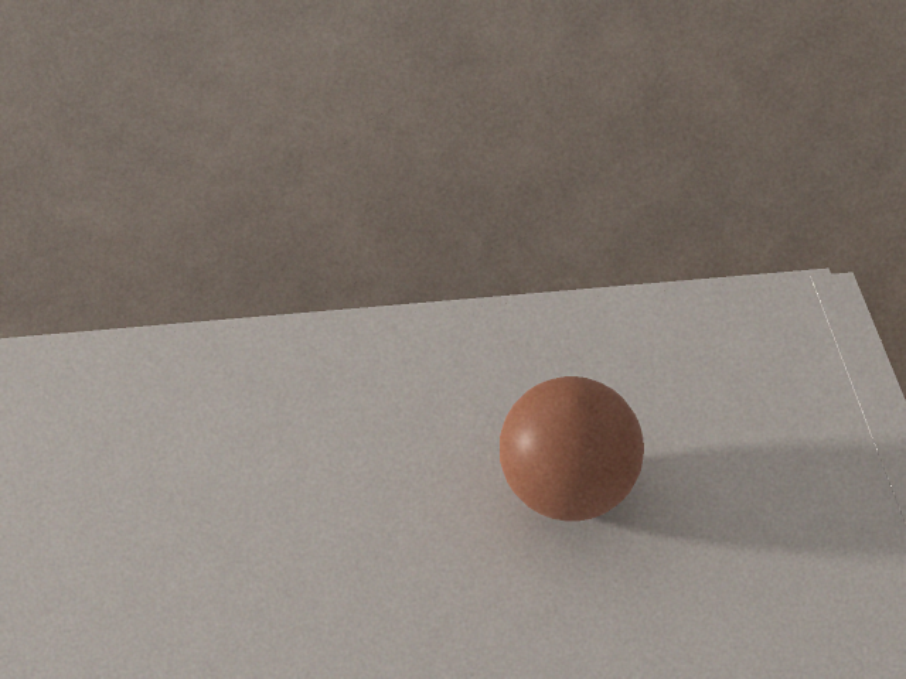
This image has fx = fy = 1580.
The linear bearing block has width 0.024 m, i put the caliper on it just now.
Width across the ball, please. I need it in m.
roughly 0.041 m
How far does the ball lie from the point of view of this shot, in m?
roughly 0.445 m
